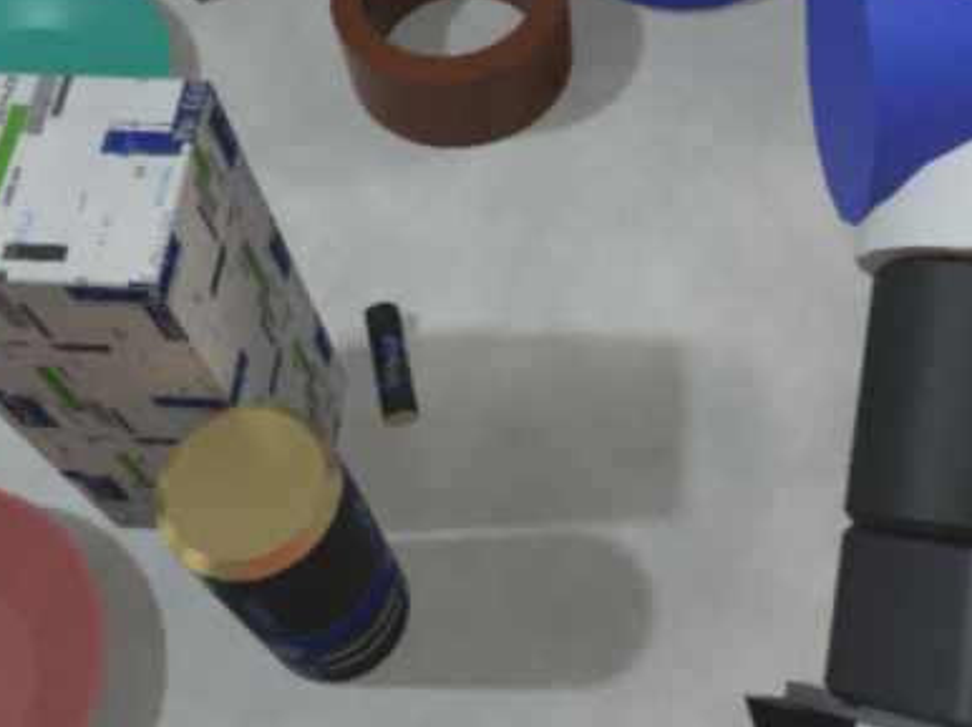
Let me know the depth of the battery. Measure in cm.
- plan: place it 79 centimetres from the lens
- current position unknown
52
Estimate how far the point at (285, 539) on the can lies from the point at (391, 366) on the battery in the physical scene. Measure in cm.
16
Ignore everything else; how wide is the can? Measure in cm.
5
